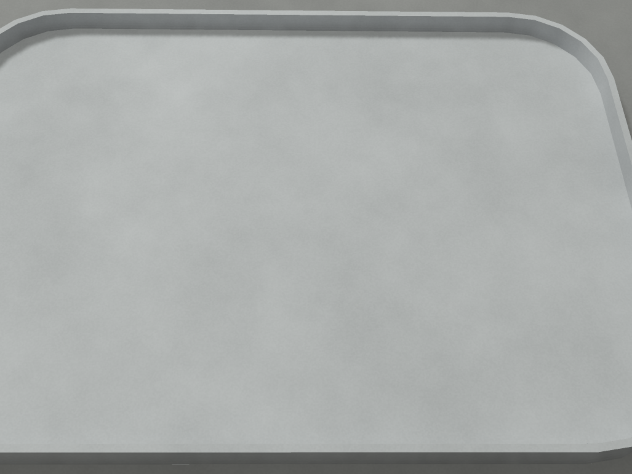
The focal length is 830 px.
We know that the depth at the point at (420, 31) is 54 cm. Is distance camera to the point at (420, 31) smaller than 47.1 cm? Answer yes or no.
No.
